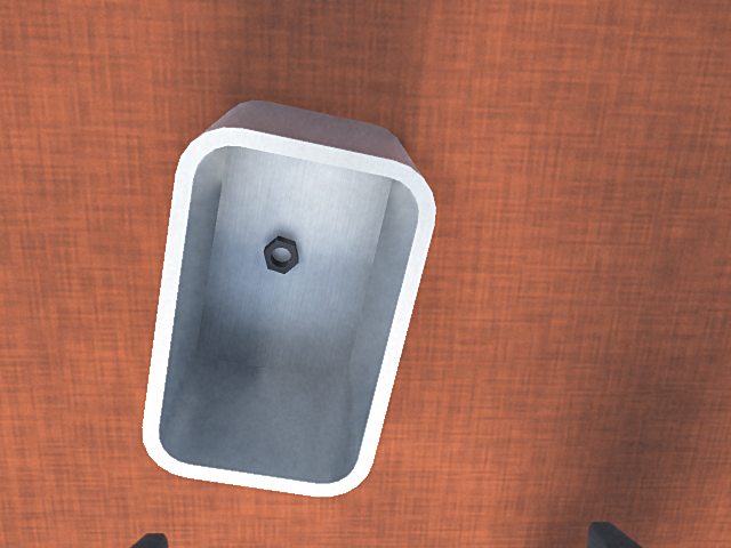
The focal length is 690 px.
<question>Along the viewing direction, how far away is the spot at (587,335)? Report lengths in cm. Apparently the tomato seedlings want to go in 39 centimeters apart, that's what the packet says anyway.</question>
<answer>That's 30.8 centimeters.</answer>
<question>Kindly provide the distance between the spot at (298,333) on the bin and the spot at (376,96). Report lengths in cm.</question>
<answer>Close to 10.5 centimeters.</answer>
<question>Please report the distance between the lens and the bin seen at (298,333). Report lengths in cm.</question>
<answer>29.7 centimeters or so.</answer>
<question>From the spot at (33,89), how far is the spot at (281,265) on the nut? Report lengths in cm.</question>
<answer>Straight line: 11.5 centimeters.</answer>
